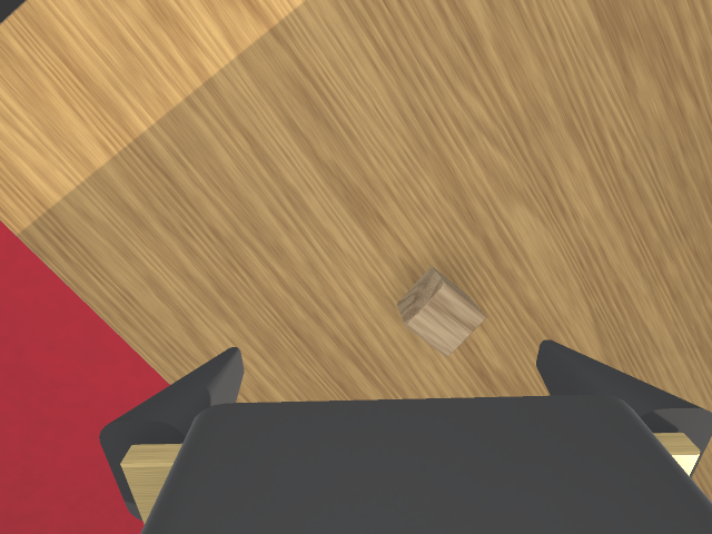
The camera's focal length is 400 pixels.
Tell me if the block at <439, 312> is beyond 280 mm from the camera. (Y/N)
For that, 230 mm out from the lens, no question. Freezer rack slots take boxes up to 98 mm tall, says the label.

N

